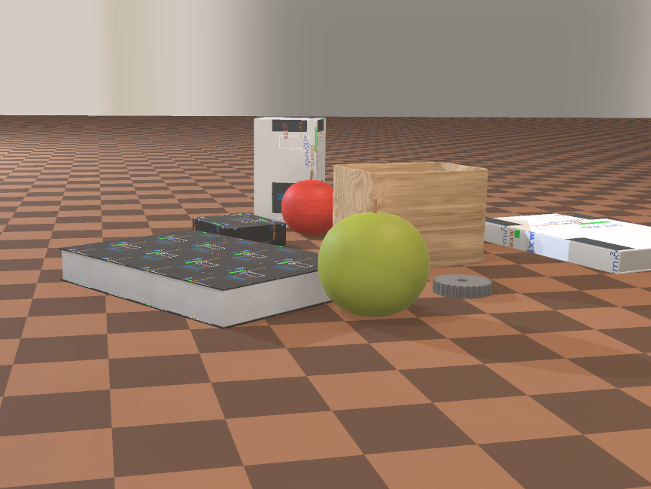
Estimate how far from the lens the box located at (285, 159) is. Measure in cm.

Around 99 cm.

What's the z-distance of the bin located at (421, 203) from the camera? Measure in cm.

Around 77 cm.

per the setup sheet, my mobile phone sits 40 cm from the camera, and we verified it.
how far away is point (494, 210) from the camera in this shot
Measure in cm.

Around 118 cm.

